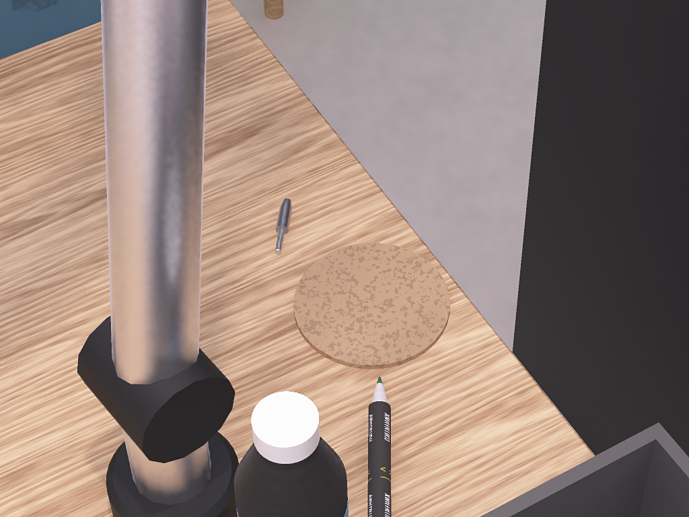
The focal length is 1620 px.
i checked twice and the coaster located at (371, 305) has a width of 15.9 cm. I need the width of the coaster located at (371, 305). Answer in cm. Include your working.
Physical size = 15.9 cm (from the question)
There's nothing to calculate: the width is 15.9 cm.
